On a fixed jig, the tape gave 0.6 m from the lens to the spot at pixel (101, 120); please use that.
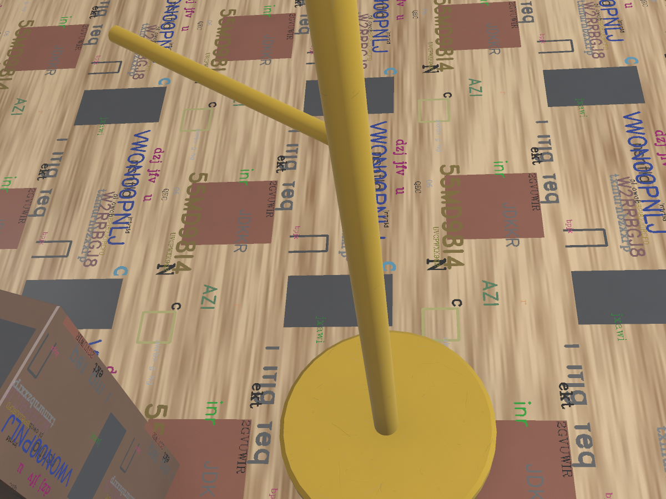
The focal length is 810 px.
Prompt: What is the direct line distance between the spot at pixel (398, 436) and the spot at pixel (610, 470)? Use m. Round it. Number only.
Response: 0.11

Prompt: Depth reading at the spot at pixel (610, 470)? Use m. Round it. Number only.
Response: 0.42

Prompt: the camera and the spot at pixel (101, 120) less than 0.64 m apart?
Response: Yes

